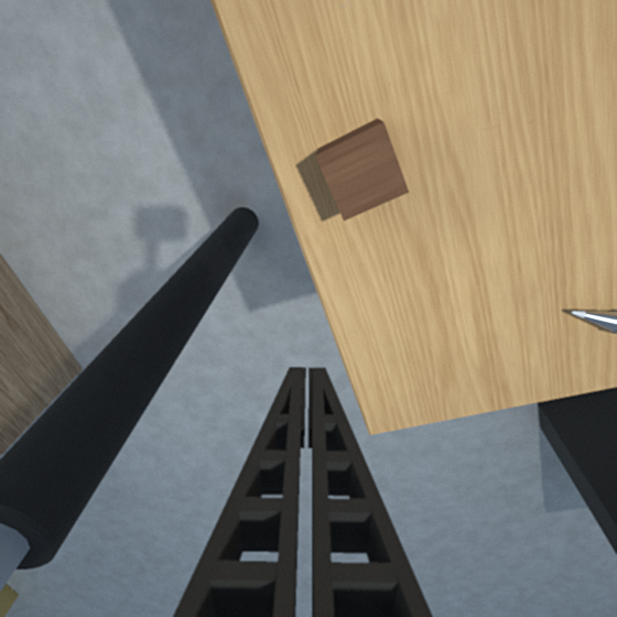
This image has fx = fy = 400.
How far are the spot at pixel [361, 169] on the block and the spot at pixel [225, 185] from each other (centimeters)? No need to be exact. 105 cm
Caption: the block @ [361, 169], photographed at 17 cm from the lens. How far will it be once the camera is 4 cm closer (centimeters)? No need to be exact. 13 cm
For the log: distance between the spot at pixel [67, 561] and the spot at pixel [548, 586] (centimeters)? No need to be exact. 240 cm
